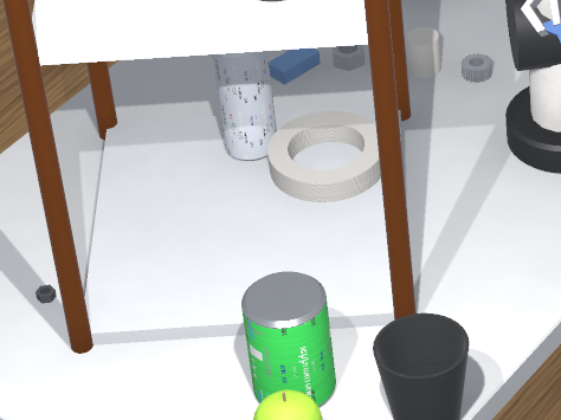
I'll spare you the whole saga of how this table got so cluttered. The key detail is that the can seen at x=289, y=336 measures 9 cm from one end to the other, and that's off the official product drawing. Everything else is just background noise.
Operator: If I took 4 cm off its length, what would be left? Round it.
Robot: 5 cm
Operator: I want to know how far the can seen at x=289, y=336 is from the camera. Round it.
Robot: 192 cm
